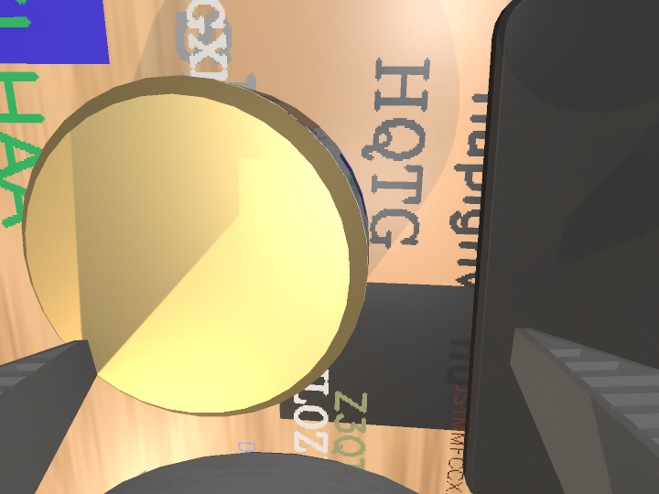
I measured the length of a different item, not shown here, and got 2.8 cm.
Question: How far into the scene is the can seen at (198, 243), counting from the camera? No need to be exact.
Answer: 10 cm

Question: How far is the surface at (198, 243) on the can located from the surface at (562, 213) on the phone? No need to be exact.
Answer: 9 cm

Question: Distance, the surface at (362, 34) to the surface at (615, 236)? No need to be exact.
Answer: 9 cm

